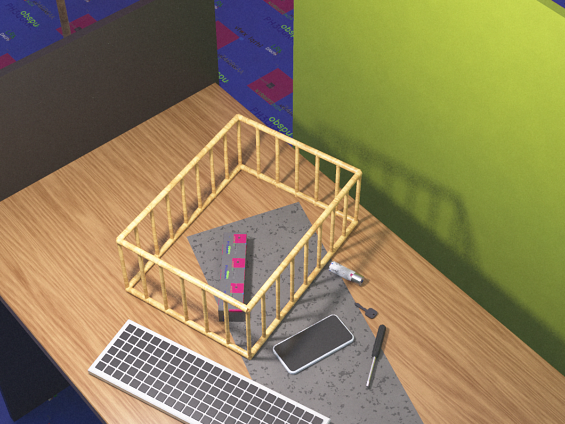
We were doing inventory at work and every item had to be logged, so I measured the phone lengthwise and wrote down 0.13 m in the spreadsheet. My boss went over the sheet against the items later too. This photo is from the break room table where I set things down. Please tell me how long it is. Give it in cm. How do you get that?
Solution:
Physical size ≈ 13.0 cm, as given
There's nothing to calculate: the length is 13.0 cm.
